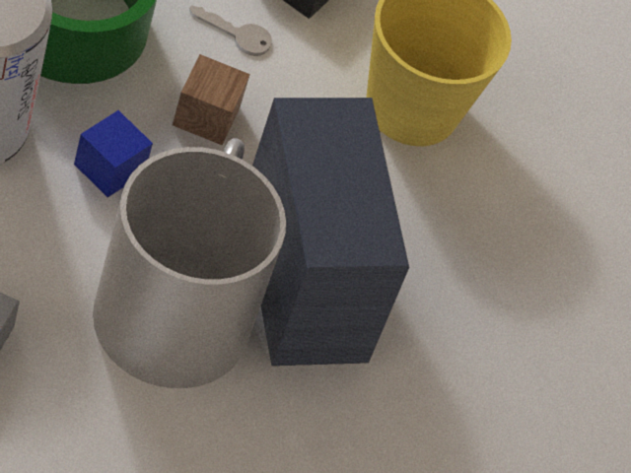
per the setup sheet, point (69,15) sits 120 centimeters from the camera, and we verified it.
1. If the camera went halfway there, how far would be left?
60 centimeters.
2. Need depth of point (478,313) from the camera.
115 centimeters.
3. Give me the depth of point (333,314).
108 centimeters.
